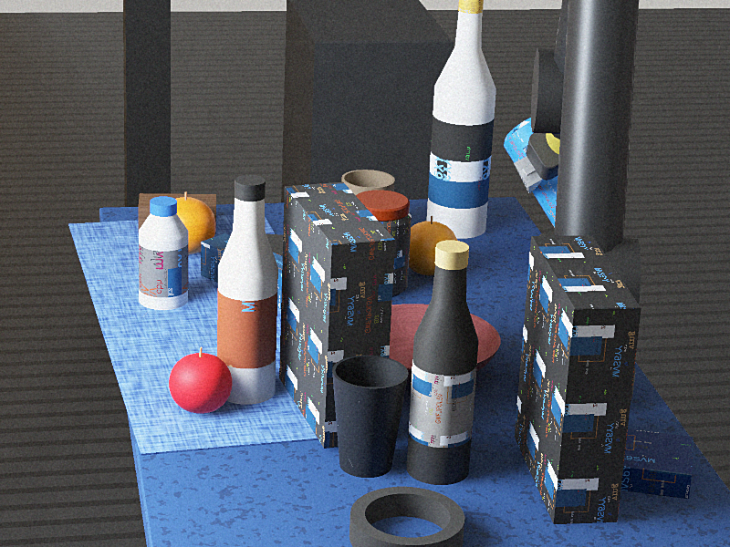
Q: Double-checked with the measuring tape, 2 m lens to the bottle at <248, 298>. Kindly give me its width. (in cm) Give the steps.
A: Depth ≈ 200.0 cm (as stated)
Edge pixels: (218, 289), (278, 290)
Size in pixels = √((278 - 218)² + (290 - 289)²) = 60 px
Focal length ≈ 1840 px
Actual size = depth · size in pixels / focal length = 200.0 · 60 / 1840 = 6.5 cm
